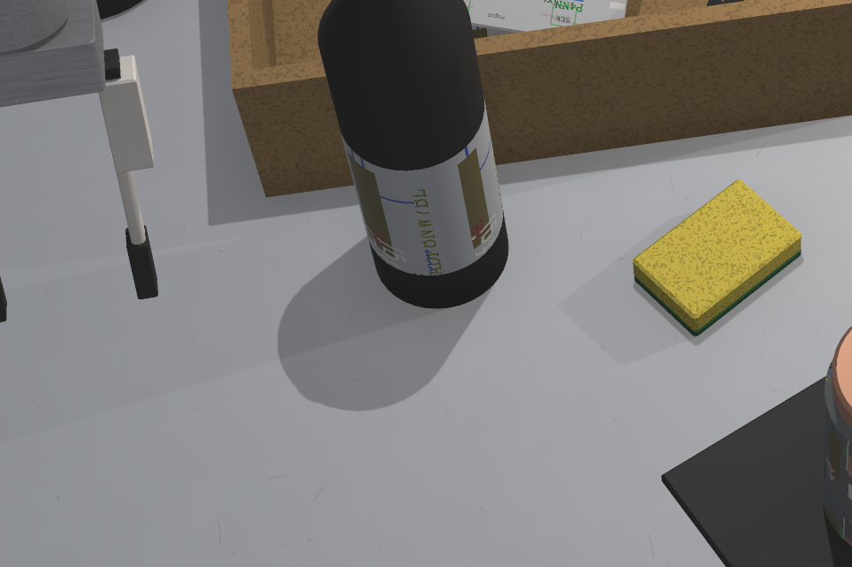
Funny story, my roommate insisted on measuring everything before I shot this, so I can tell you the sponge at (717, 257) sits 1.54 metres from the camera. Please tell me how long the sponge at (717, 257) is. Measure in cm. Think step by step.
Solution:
Depth ~ 154.0 cm (from the question)
Opposite edges: (658, 303), (775, 210)
Size in pixels = sqrt((775 - 658)**2 + (303 - 210)**2) = 149 px
Focal length ~ 2420 px
Physical size = depth * size in pixels / focal length = 154.0 * 149 / 2420 = 9.5 cm
